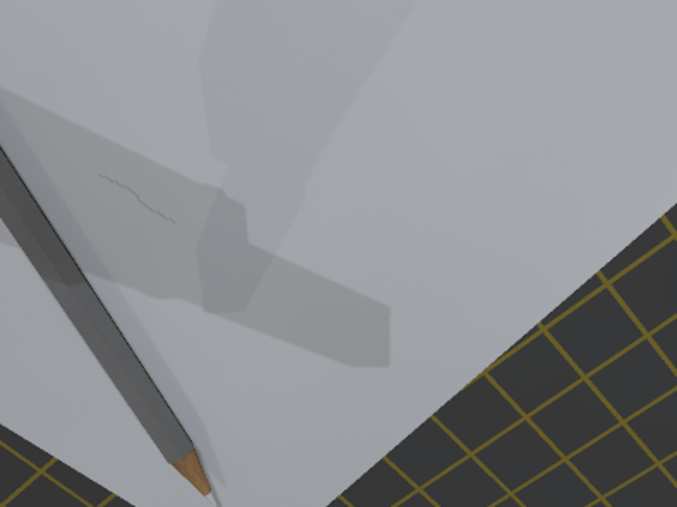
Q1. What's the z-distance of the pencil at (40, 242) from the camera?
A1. ~12.9 centimetres.

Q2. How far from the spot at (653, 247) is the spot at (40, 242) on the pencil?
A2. ~14.6 centimetres.

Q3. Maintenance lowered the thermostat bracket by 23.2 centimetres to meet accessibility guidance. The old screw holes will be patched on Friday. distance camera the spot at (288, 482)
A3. ~15.7 centimetres.

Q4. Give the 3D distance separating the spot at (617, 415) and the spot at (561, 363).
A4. ~2.5 centimetres.

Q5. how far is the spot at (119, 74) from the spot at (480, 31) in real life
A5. ~7.9 centimetres.

